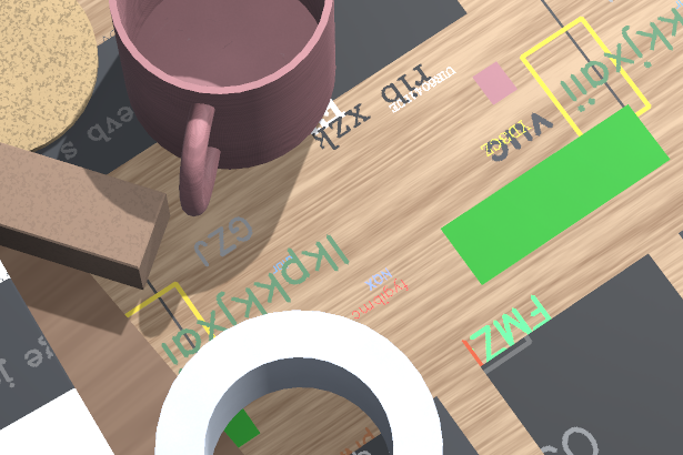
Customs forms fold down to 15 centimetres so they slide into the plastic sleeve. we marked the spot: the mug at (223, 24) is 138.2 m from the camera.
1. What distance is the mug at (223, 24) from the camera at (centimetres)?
About 138.2 centimetres, going by the photo. Is 138.2 m a typo?
